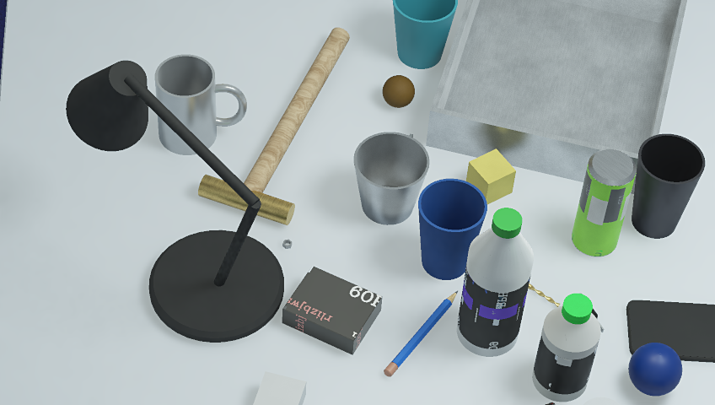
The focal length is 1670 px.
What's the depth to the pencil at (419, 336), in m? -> 1.82 m
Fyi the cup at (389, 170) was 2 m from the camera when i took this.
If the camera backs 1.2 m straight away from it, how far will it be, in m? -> 3.2 m
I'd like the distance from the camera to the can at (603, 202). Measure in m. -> 1.88 m
